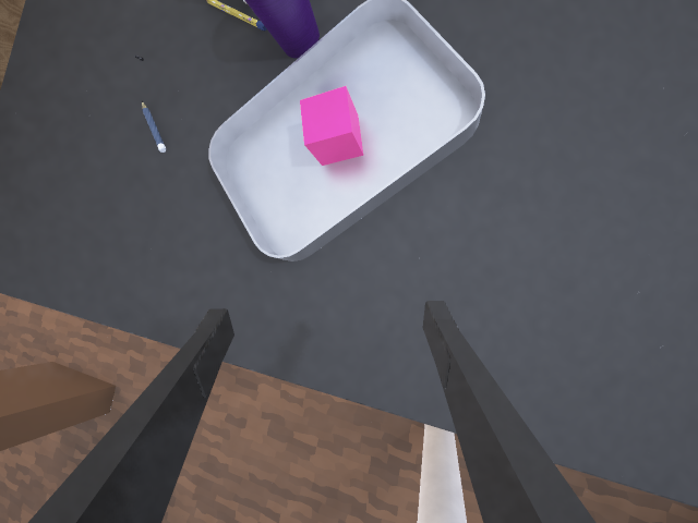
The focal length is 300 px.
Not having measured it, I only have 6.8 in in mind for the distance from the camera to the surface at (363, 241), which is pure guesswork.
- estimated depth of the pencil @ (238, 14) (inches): 16.6
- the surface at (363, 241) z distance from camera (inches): 13.5
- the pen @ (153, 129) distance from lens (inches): 17.3
